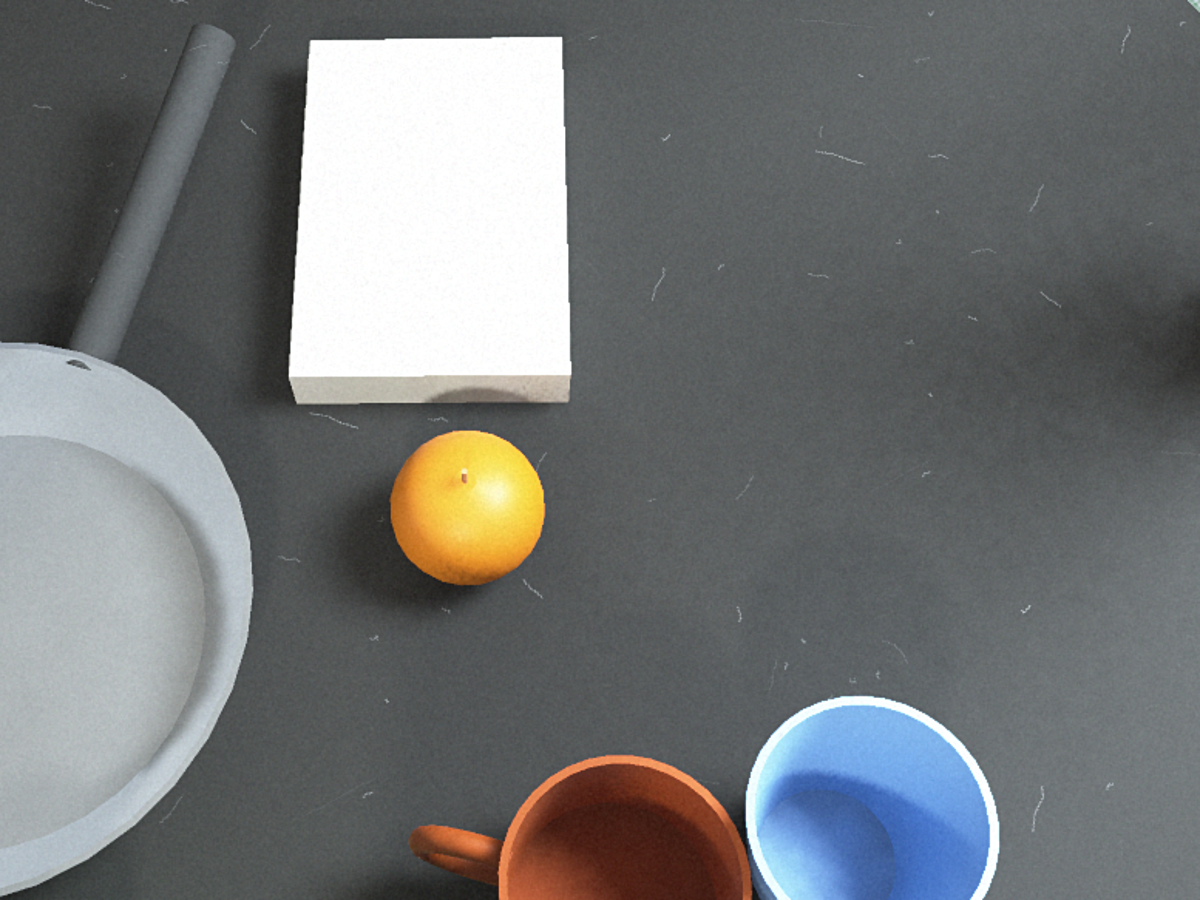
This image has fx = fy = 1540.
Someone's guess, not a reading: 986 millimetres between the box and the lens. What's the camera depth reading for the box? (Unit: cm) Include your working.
True size ≈ 12.5 cm
Opposite edges: (299, 221), (566, 219)
Size in the image = √((566 - 299)² + (221 - 219)²) = 267 px
Distance = focal length × true size / size in the image = 1540 × 12.5 / 267 = 72.1 cm
